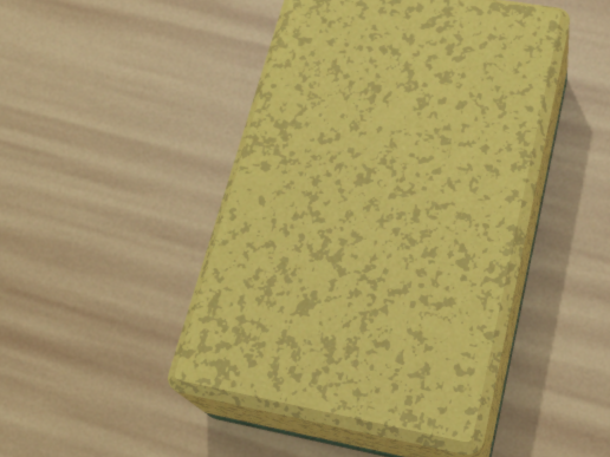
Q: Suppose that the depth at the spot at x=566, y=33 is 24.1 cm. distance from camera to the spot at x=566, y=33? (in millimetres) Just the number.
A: 241
